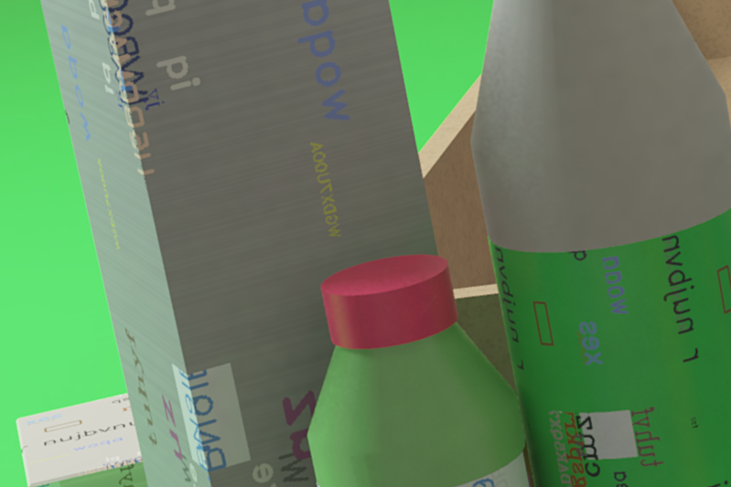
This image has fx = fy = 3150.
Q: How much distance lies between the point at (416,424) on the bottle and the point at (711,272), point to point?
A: Roughly 75 millimetres.
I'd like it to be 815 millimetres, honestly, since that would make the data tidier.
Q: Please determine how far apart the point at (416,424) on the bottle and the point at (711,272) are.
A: Close to 75 millimetres.
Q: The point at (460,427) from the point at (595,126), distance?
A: It's about 75 millimetres.
